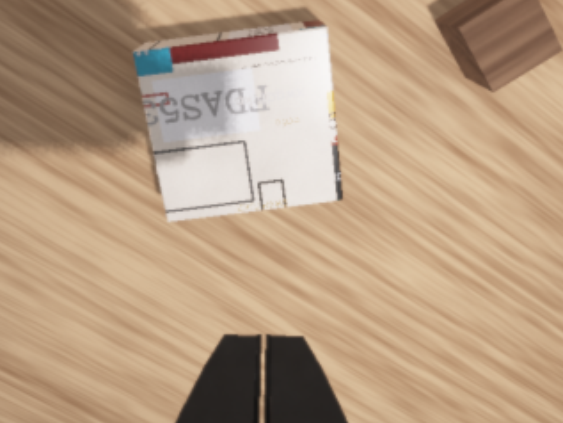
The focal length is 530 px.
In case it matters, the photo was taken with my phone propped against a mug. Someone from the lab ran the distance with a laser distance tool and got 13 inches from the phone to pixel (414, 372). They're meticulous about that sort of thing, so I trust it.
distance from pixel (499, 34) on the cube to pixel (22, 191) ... 9.4 inches
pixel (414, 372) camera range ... 13 inches
